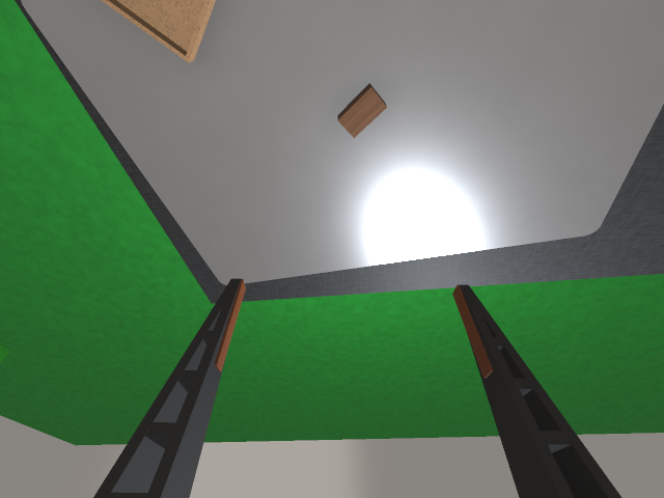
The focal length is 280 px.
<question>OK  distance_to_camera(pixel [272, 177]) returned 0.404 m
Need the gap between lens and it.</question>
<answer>0.404 m</answer>
